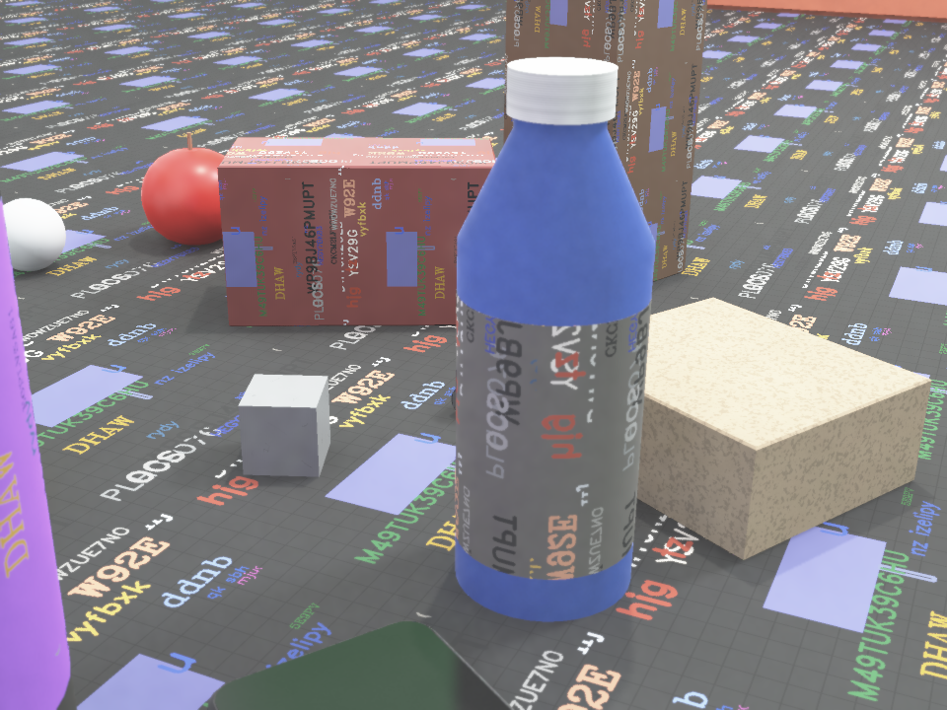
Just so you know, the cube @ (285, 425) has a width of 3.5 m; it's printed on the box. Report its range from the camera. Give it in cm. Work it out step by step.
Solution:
3.5 m can't be right, so I'll go by the picture.
Actual span ≈ 3.5 cm
Edge pixels: (240, 426), (329, 426)
Span in the image = 329 - 240 = 89 px
Focal length ≈ 1170 px
Distance = focal length · actual span / span in the image = 1170 · 3.5 / 89 = 46.0 cm
